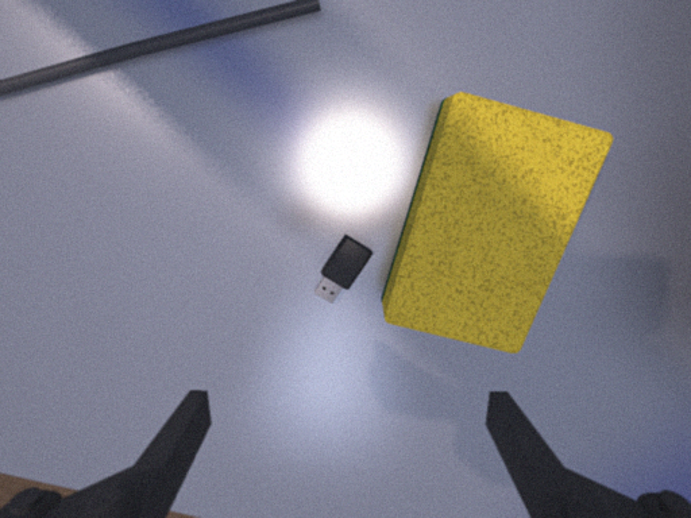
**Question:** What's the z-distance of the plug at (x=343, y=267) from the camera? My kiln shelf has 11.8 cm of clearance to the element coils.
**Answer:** 21.2 cm.

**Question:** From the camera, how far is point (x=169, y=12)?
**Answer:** 18.4 cm.

